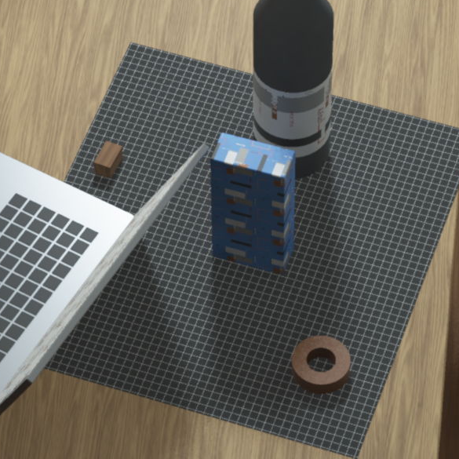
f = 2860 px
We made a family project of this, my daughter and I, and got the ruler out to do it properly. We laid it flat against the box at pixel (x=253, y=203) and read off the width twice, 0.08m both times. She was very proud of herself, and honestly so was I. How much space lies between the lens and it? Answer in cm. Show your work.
Actual size ~ 8.0 cm, as given
Edges: (211, 202), (293, 204)
Size in pixels = sqrt((293 - 211)**2 + (204 - 202)**2) = 82 px
Distance from the camera = focal length * actual size / size in pixels = 2860 * 8.0 / 82 = 279.0 cm
